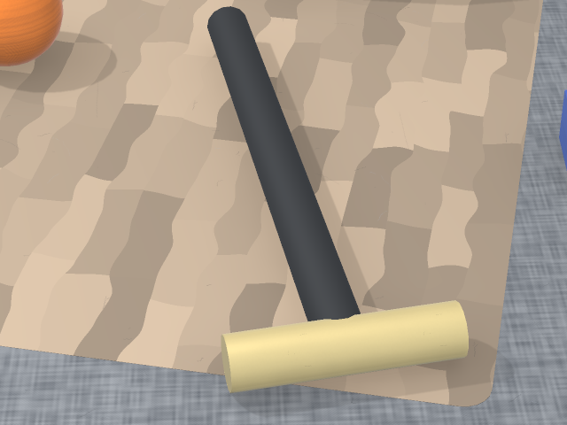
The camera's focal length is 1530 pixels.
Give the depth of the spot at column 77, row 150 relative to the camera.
0.85 metres
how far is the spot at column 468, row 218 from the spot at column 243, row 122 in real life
0.14 metres
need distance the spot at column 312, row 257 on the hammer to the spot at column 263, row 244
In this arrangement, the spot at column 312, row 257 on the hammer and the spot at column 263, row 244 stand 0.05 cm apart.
It looks closer to 0.05 metres, so I'd double-check that 0.05 cm.
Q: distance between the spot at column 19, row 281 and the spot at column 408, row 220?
0.2 metres
